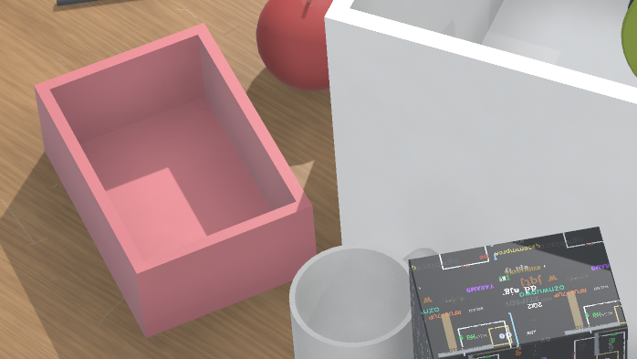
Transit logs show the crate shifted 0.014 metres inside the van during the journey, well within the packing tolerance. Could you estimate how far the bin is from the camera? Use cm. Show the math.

Physical span ≈ 11.7 cm
Opposite edges: (84, 225), (266, 127)
Apparent span = √((266 - 84)² + (225 - 127)²) = 207 px
Focal length ≈ 3910 px
Distance = focal length × physical span / apparent span = 3910 × 11.7 / 207 = 221.0 cm
